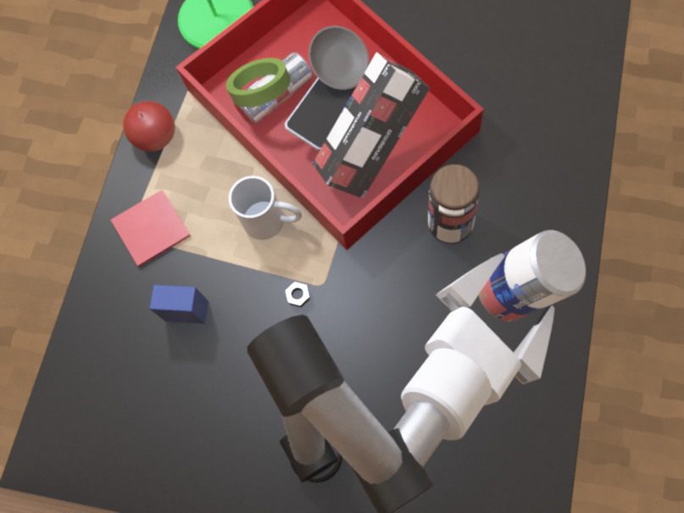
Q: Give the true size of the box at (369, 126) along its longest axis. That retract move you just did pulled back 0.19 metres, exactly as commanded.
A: Probably 0.206 metres.
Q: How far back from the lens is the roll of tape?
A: 1.277 metres.
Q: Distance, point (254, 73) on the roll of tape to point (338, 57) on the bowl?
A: Straight line: 0.139 metres.
